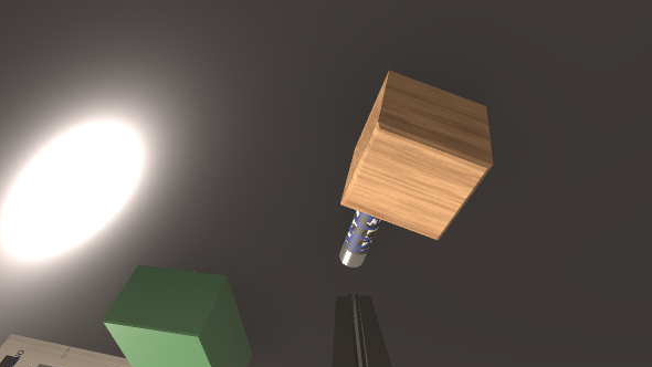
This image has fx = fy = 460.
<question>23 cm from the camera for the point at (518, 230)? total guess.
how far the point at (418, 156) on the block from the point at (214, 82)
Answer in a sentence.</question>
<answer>A string stretched from the point at (418, 156) on the block to the point at (214, 82) would measure 8 cm.</answer>
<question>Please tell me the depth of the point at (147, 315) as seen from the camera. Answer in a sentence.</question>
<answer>The point at (147, 315) has a depth from the camera of 21.9 cm.</answer>
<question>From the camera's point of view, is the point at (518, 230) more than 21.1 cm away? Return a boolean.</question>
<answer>false</answer>
